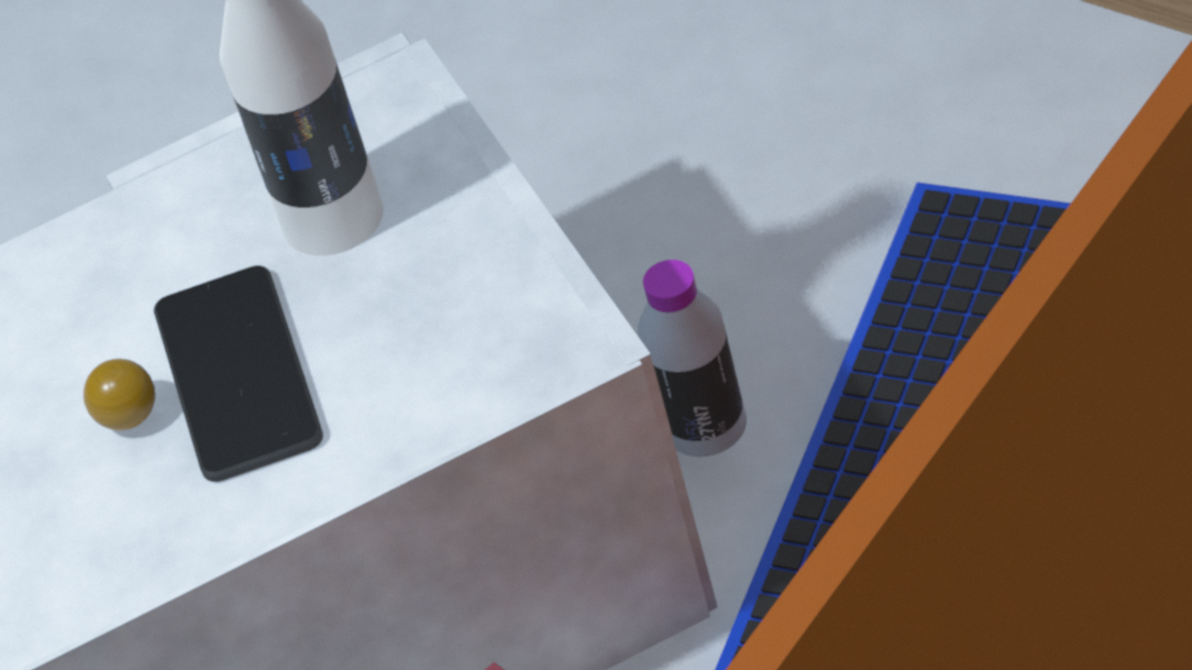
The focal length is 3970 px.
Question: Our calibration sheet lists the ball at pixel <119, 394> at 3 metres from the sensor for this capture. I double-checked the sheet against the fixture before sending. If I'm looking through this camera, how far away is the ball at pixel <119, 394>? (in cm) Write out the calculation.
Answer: Distance ≈ 300.0 cm (given)
There's nothing to calculate: the depth is 300.0 cm.
